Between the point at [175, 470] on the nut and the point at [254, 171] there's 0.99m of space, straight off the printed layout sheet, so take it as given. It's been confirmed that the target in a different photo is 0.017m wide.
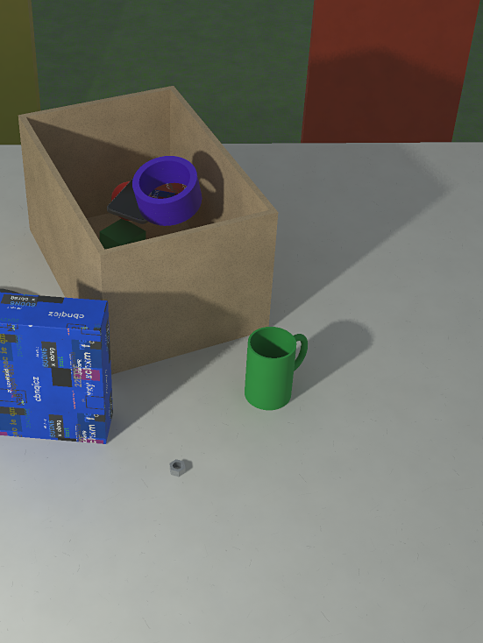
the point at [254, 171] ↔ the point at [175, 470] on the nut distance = 0.99m
